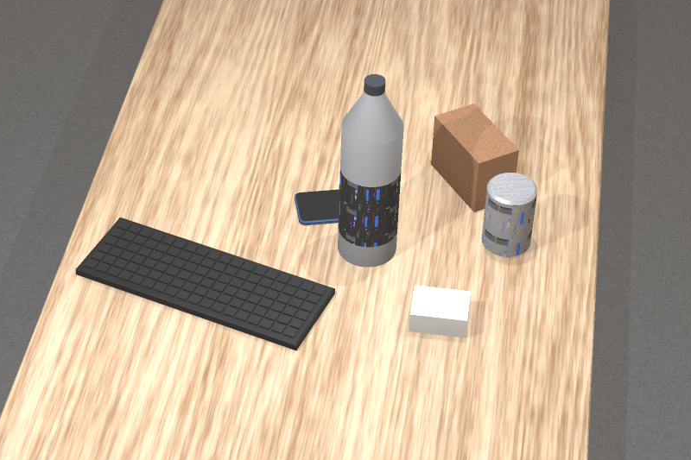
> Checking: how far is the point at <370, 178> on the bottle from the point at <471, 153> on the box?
Around 0.2 m.
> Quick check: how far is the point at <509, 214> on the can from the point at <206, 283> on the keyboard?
Around 0.5 m.
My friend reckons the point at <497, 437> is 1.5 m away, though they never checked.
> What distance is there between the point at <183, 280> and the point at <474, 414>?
Around 0.5 m.
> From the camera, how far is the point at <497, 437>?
Around 2.3 m.
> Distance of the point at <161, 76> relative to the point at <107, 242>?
Around 0.4 m.
